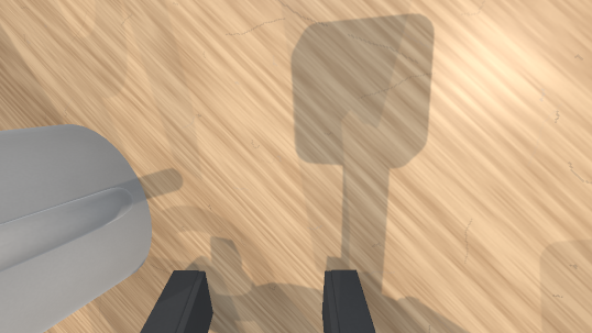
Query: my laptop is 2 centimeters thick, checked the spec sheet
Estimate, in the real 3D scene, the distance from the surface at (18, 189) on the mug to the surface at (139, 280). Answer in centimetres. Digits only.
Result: 7.7
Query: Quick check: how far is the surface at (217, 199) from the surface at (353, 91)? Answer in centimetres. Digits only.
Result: 6.9
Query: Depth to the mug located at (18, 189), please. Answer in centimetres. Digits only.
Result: 9.9
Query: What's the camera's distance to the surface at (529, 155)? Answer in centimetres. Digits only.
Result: 8.1
